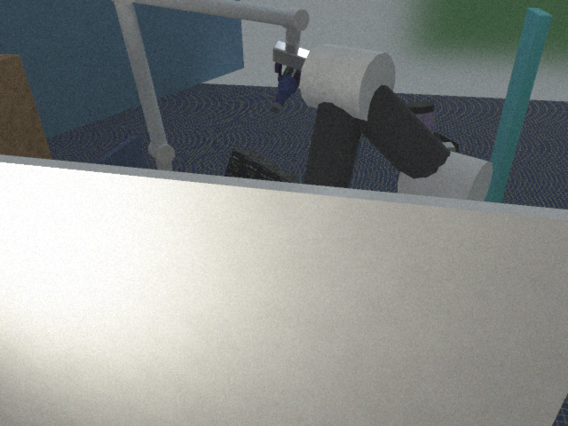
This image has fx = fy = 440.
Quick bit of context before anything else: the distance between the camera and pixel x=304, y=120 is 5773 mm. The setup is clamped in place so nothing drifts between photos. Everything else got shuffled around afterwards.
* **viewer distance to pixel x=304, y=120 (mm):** 5773
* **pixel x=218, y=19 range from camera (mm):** 7354
